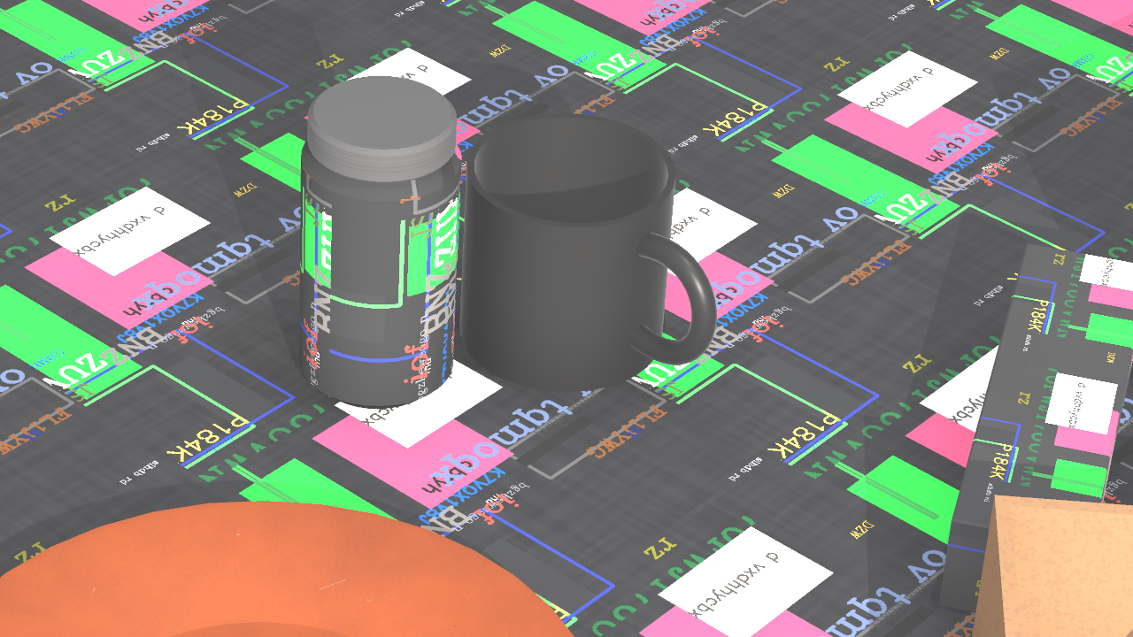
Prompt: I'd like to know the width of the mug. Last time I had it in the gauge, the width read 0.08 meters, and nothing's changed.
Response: 0.08 meters

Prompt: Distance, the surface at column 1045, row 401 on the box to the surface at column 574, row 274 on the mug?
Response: 0.16 meters

